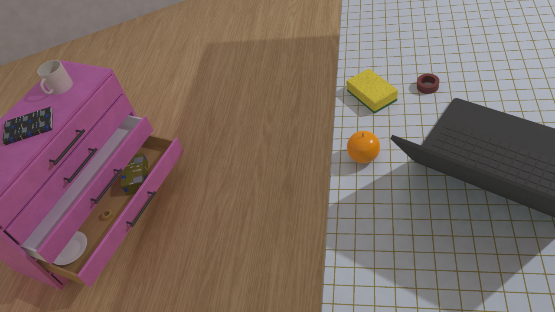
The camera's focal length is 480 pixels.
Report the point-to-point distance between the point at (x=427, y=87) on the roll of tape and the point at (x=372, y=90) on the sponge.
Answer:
about 12.6 cm
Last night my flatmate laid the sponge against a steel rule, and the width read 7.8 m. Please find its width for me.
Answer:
I think there's been a mix-up: it looks like 7.8 cm, not 7.8 m.
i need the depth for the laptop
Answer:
about 96.8 cm
